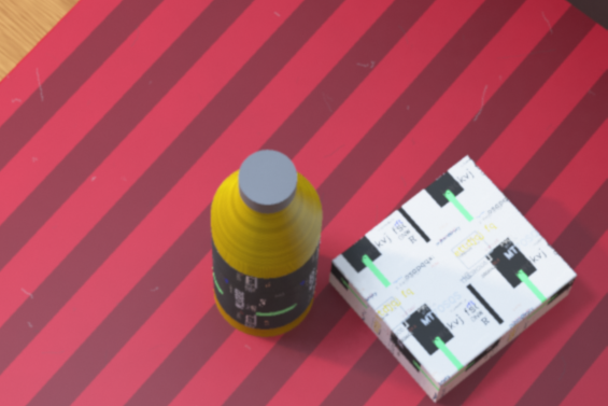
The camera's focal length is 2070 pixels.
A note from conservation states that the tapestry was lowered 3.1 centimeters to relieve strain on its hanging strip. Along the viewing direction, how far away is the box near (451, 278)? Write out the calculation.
True size ≈ 10.9 cm
Edges: (378, 336), (523, 217)
Apparent size = √((523 - 378)² + (336 - 217)²) = 188 px
Depth = focal length × true size / apparent size = 2070 × 10.9 / 188 = 120.0 cm
